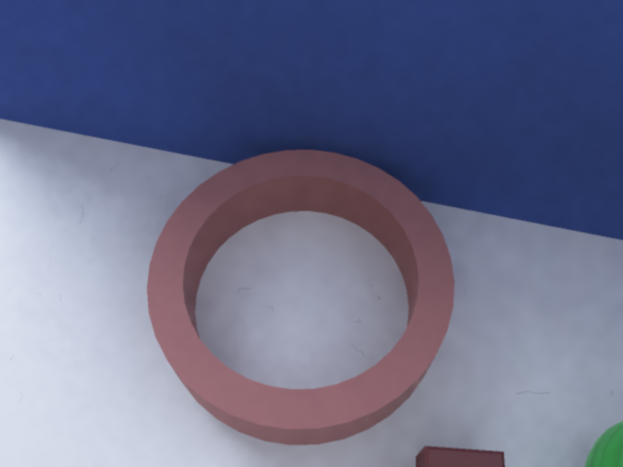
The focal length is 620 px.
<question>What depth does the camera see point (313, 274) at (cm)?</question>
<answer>22.6 cm</answer>
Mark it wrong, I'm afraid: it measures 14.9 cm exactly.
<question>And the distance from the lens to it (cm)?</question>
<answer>14.9 cm</answer>
